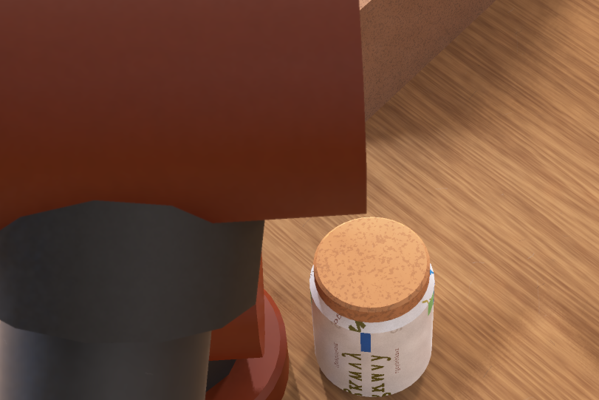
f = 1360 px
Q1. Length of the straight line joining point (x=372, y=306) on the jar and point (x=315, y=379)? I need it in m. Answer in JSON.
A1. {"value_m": 0.109}

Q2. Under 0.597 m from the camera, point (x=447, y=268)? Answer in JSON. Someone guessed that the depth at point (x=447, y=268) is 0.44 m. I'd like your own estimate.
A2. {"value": false}

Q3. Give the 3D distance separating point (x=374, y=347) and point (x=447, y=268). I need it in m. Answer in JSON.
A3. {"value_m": 0.134}

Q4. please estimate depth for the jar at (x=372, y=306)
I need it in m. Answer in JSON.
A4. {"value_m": 0.81}

